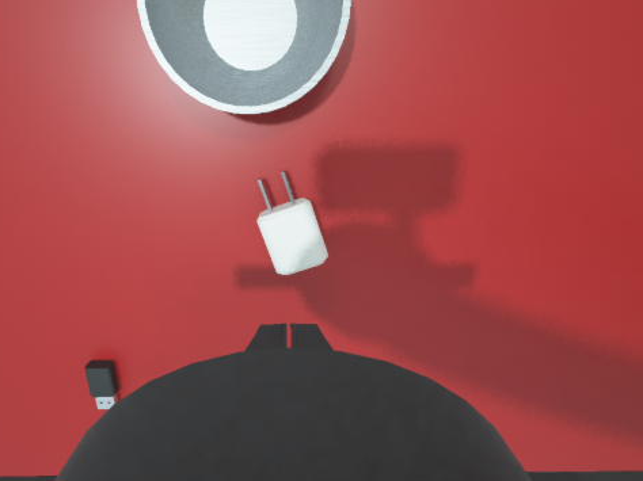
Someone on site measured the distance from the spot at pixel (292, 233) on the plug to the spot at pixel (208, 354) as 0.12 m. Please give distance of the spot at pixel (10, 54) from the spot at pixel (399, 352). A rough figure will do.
0.31 m

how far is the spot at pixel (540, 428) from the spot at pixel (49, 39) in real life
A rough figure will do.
0.44 m

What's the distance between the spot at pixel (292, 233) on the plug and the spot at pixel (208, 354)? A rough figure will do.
0.12 m

